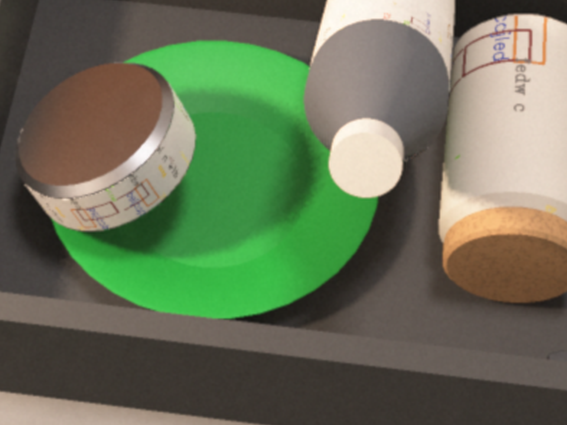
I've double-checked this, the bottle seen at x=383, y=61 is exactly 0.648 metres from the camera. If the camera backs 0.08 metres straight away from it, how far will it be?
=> 0.728 metres
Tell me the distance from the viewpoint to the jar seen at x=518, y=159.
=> 0.708 metres
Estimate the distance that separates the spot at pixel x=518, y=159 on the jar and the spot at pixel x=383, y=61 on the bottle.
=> 0.097 metres
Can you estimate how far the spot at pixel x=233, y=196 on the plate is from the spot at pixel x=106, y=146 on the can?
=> 0.089 metres
